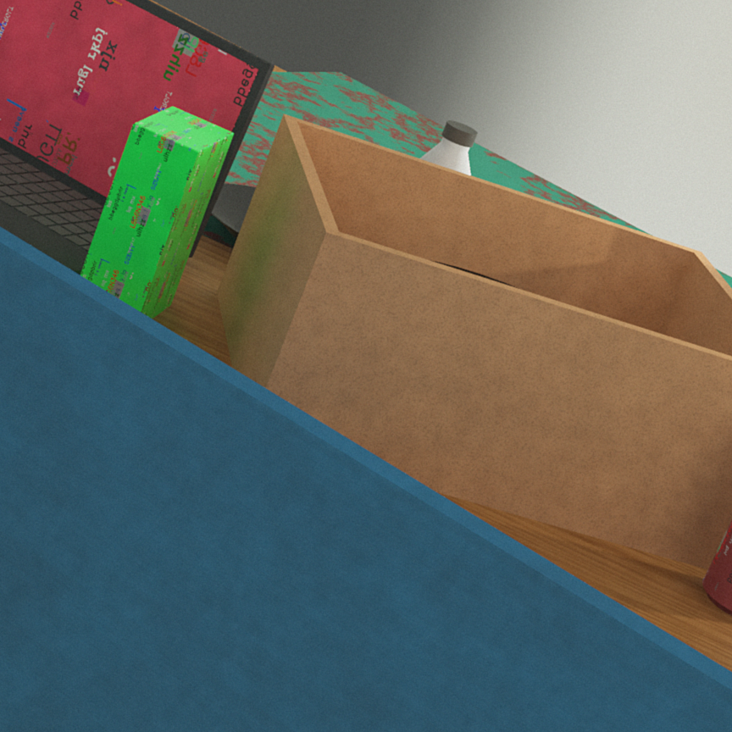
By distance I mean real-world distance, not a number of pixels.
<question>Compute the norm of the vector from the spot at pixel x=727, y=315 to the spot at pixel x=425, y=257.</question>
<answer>It comes to 0.27 m.</answer>
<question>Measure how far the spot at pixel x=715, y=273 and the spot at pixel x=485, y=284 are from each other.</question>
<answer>Approximately 0.36 m.</answer>
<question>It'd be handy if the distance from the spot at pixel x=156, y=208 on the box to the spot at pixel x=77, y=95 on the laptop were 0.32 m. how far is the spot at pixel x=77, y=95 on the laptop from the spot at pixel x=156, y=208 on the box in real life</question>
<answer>approx 0.31 m</answer>
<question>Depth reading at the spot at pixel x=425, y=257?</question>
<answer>The depth is 1.86 m.</answer>
